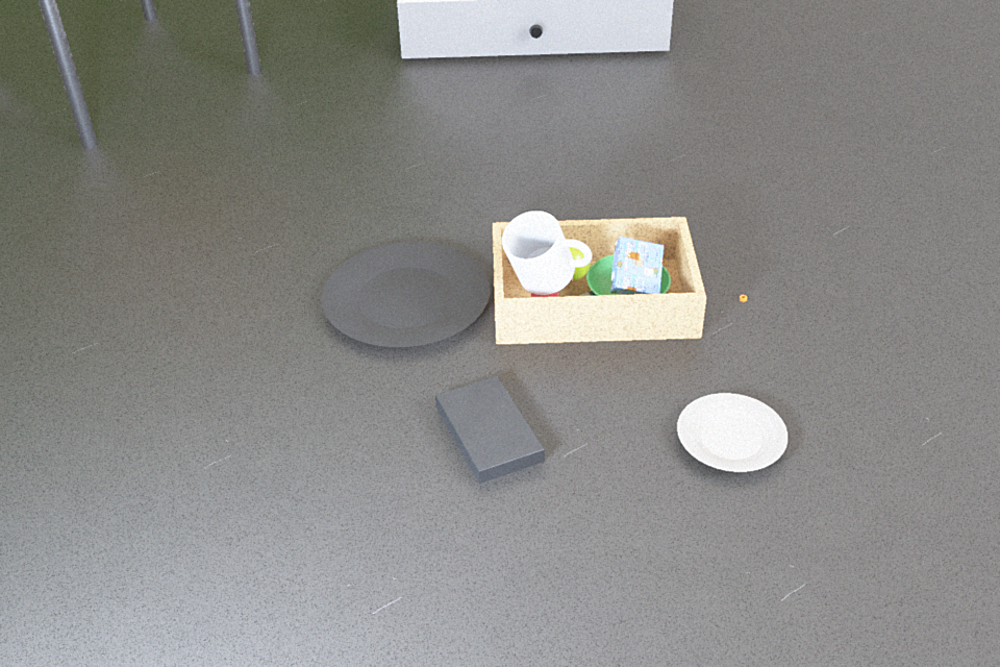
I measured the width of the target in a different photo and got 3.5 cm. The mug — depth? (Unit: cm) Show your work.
Physical span ≈ 11.9 cm
Edges: (511, 222), (569, 280)
Span in pixels = √((569 - 511)² + (280 - 222)²) = 82 px
Focal length ≈ 1120 px
Distance from the camera = focal length × physical span / span in pixels = 1120 × 11.9 / 82 = 162.5 cm
